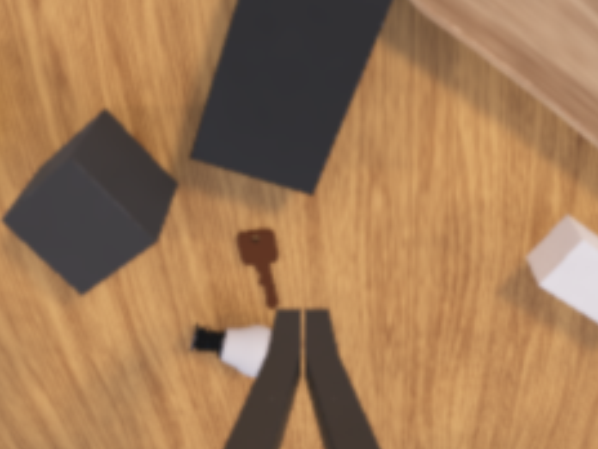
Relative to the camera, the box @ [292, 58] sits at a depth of 22.8 cm.
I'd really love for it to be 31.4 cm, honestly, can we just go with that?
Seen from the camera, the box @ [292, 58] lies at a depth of 22.8 cm.
